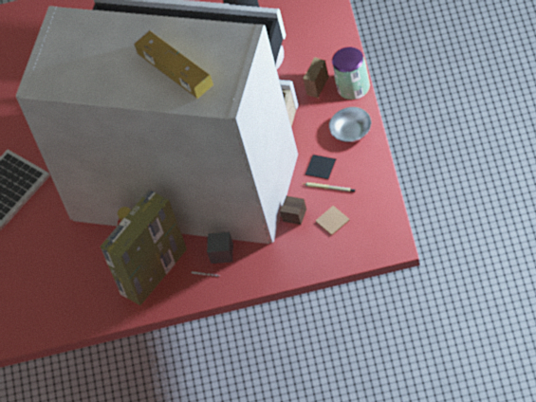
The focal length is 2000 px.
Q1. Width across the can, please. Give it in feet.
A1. 0.2 feet

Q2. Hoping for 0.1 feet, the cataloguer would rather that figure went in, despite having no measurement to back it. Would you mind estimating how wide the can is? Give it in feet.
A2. 0.2 feet

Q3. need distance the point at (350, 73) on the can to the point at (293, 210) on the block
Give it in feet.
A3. 1.2 feet

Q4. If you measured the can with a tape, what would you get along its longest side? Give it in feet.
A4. 0.4 feet

